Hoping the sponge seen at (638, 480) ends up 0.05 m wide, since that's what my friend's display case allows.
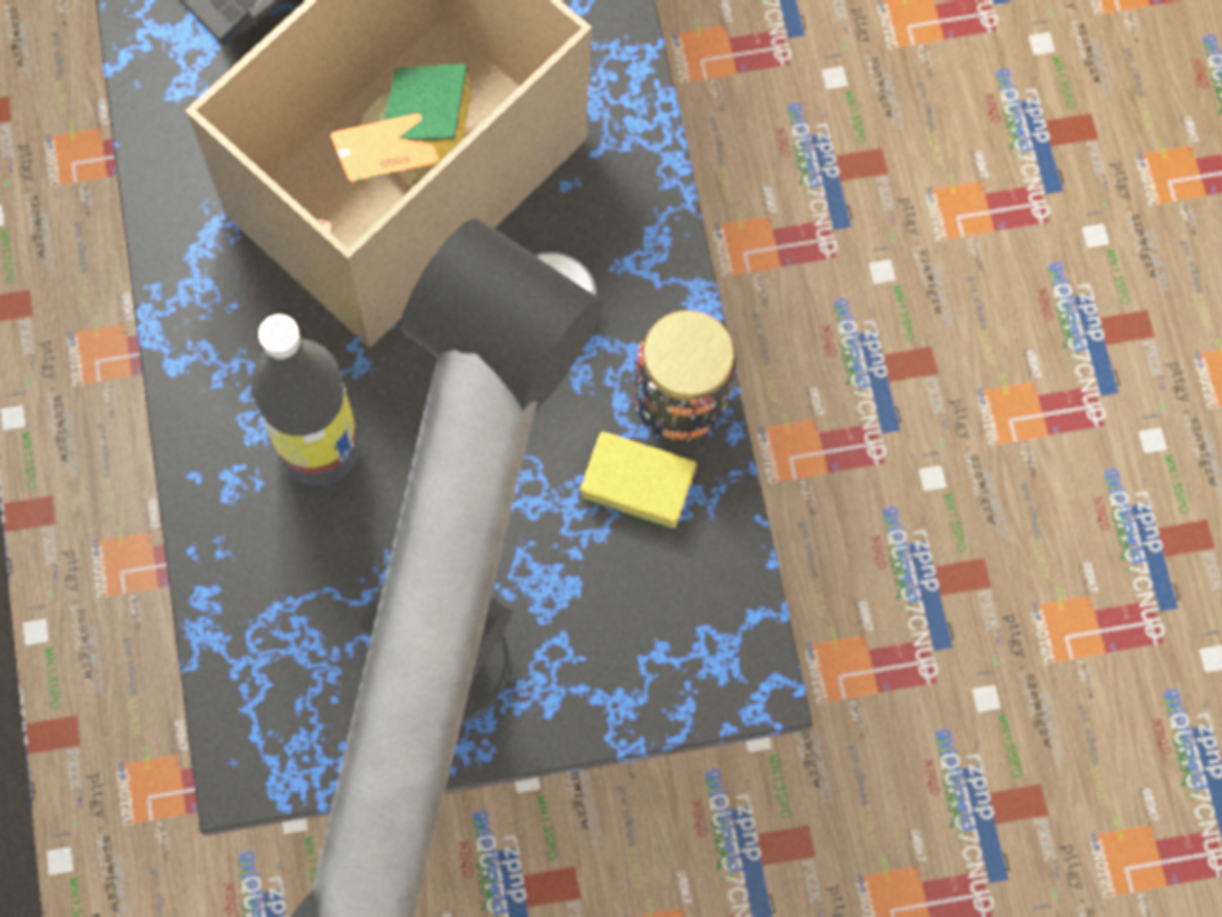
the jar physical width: 0.08 m
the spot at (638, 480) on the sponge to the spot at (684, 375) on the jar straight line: 0.12 m
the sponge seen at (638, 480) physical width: 0.06 m
